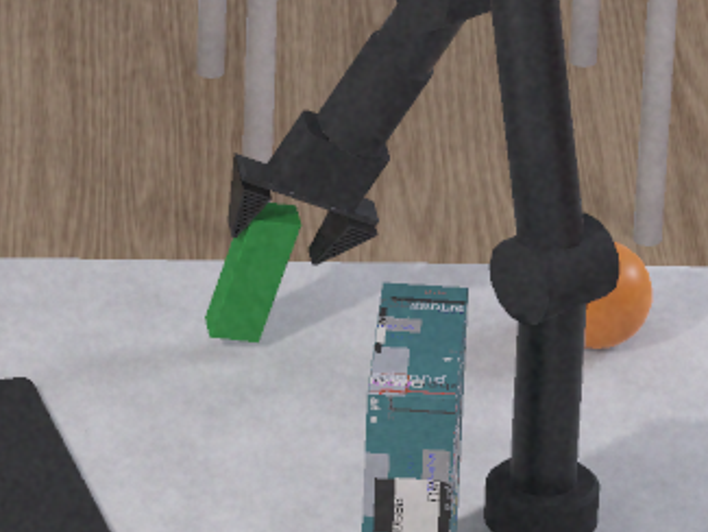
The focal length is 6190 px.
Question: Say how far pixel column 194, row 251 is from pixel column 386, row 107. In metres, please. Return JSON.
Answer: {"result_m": 1.61}

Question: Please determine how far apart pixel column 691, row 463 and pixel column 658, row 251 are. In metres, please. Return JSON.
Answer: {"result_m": 1.62}

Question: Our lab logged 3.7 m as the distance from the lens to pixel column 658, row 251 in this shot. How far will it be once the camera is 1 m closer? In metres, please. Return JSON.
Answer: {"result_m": 2.7}

